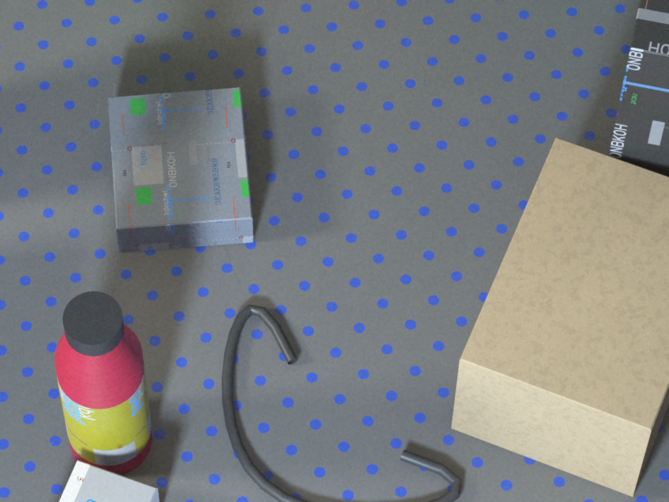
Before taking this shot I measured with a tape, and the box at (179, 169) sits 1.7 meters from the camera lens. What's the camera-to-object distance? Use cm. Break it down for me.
Distance from the camera ≈ 170.0 cm (as stated)
There's nothing to calculate: the depth is 170.0 cm.
